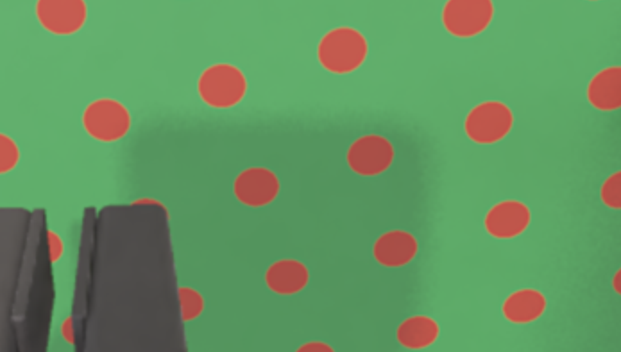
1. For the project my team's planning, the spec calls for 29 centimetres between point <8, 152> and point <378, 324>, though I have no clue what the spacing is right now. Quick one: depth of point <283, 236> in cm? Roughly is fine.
19 centimetres
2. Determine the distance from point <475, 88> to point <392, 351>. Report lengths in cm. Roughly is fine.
6 centimetres
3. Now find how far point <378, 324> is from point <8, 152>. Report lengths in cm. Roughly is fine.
8 centimetres
